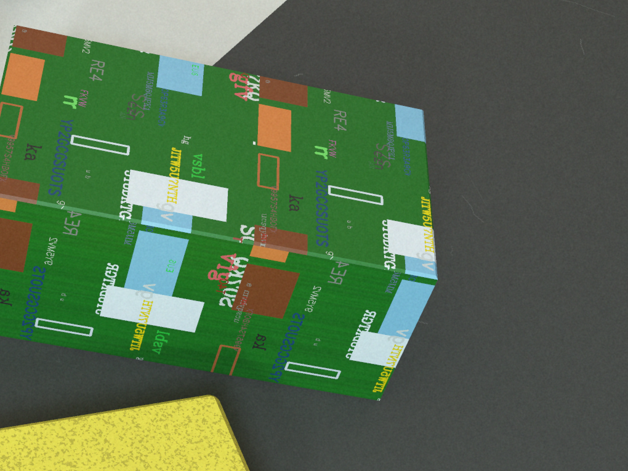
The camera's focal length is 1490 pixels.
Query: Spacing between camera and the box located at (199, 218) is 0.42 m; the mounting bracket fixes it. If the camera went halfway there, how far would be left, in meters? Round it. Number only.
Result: 0.21
